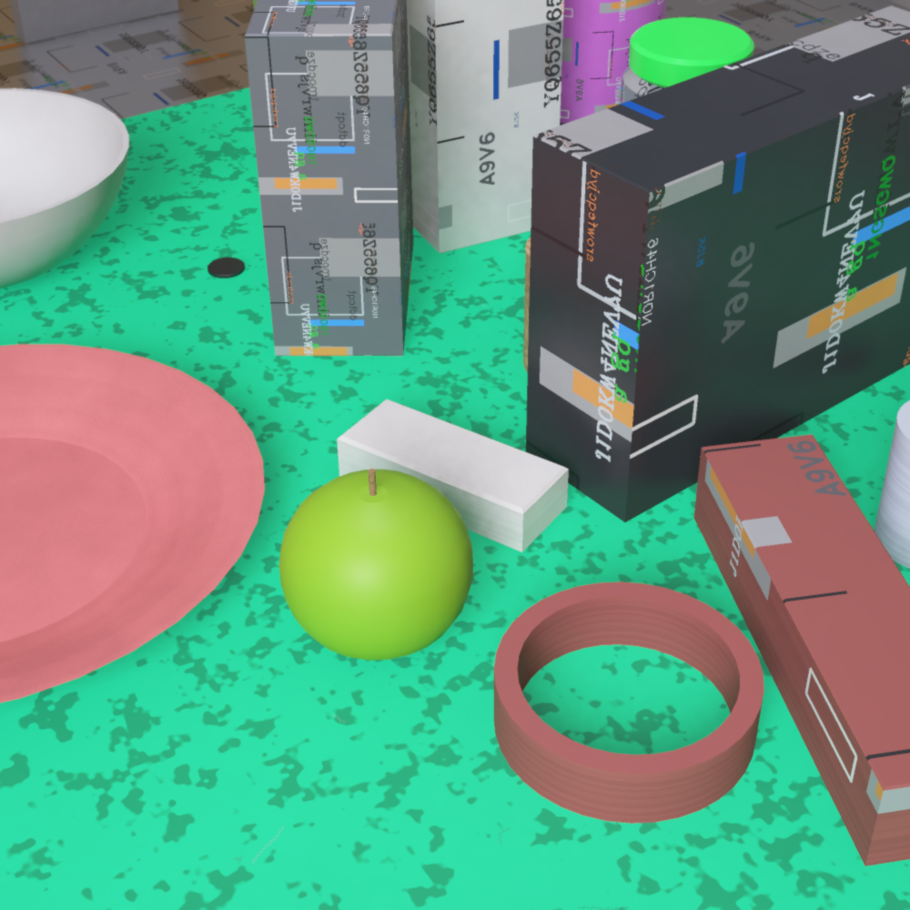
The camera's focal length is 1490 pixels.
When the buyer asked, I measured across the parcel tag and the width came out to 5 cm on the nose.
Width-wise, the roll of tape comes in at 8.9 cm.
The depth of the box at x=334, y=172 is 66 cm.
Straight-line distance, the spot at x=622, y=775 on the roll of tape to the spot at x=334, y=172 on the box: 31.1 cm.
